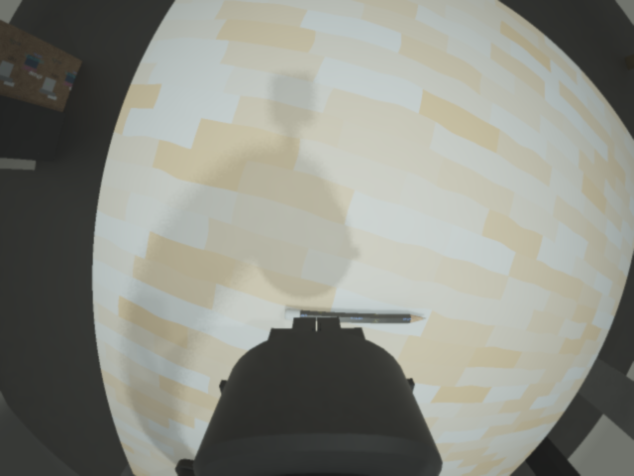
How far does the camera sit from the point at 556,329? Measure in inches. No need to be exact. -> 10in or so.
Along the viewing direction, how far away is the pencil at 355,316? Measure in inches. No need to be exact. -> Looks like 9in.
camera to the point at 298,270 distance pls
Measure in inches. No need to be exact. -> I'd estimate 9in.
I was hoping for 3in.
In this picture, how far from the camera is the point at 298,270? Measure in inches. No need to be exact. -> The camera is 9in from the point at 298,270.
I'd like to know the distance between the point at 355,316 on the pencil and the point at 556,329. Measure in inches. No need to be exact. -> Around 13in.
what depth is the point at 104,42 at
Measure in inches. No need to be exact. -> The depth is 28in.
